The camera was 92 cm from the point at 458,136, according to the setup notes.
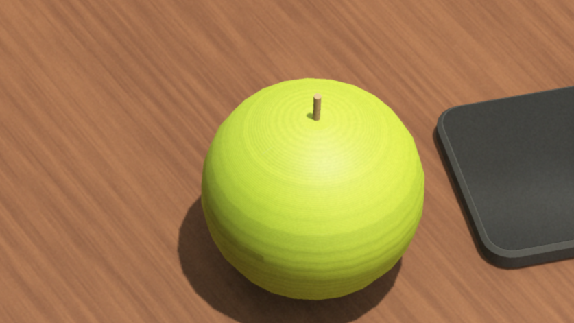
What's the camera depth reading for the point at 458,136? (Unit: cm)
92 cm

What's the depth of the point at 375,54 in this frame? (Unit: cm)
95.3 cm

